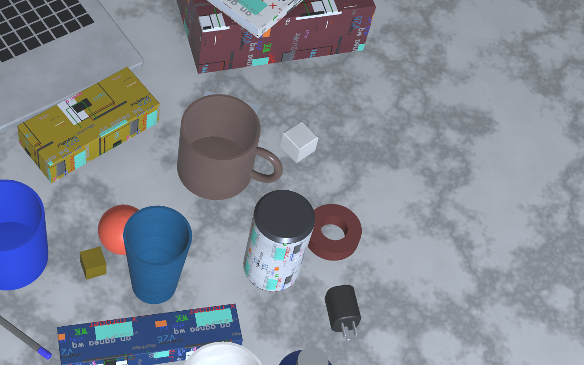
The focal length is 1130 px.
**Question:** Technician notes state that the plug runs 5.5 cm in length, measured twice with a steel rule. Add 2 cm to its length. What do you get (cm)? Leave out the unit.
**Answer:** 7.5

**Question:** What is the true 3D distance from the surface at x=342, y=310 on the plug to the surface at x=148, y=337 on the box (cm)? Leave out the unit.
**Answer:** 19.3

